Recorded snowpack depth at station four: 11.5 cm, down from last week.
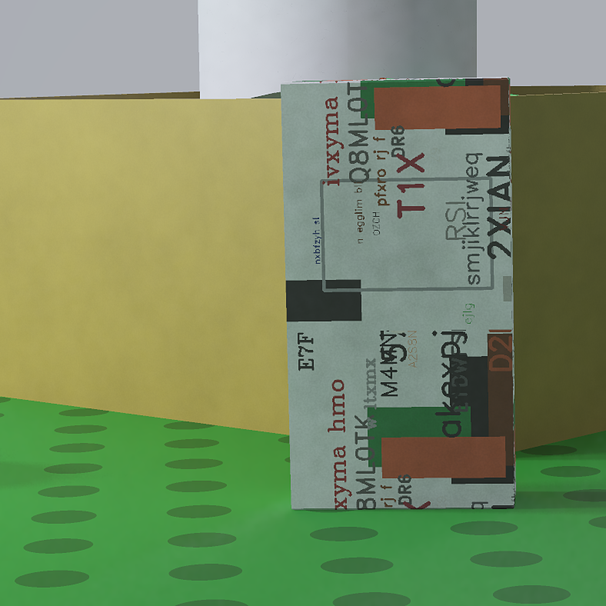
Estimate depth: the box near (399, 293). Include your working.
Real size ~ 18.0 cm
Edges: (395, 79), (401, 508)
Apparent size = sqrt((401 - 395)**2 + (508 - 79)**2) = 429 px
Focal length ~ 2230 px
Depth = focal length * real size / apparent size = 2230 * 18.0 / 429 = 93.6 cm
